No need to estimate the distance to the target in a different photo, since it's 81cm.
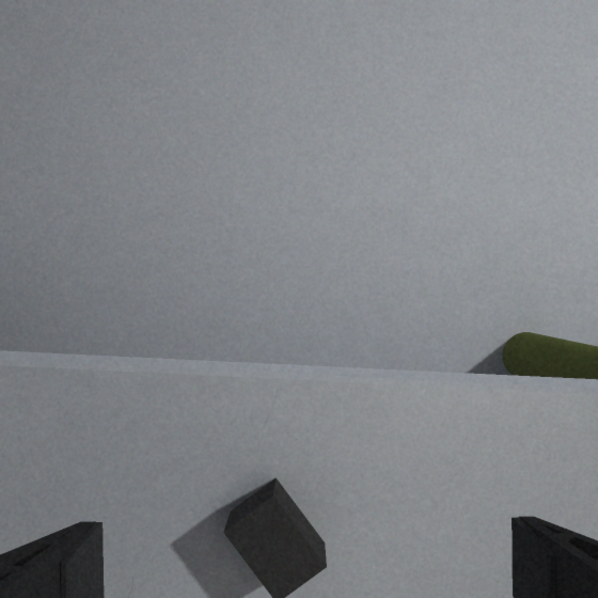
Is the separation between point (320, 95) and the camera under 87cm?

No.

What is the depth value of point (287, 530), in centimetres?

The distance between the lens and point (287, 530) is 21cm.

